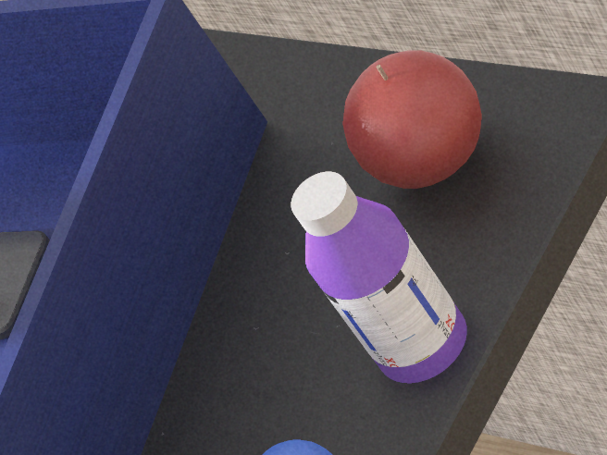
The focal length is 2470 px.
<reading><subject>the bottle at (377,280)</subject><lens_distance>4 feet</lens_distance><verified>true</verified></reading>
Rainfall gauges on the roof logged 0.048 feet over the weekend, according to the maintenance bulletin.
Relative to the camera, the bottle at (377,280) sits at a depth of 4 feet.
